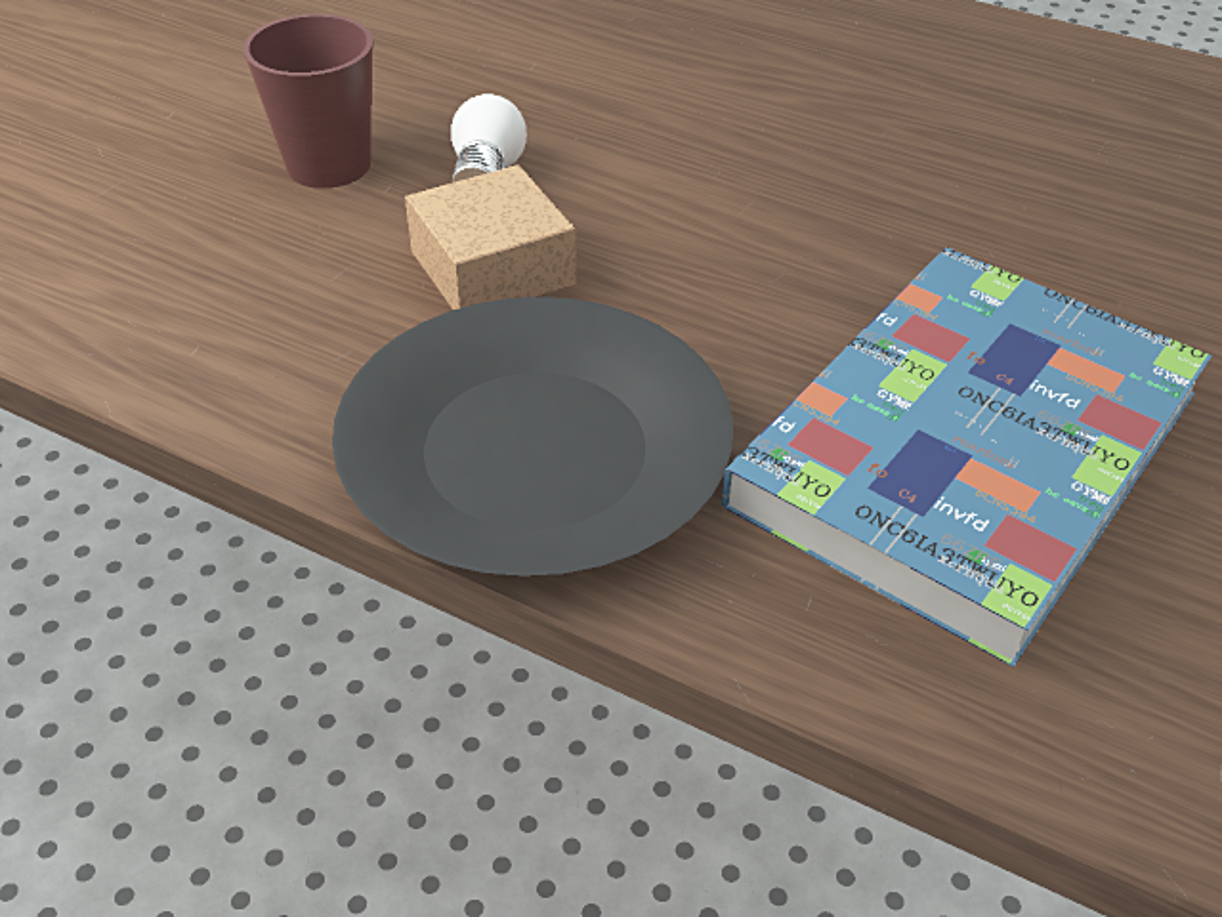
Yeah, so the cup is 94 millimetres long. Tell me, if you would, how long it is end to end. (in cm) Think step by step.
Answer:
Real size ~ 9.4 cm (given)
There's nothing to calculate: the length is 9.4 cm.
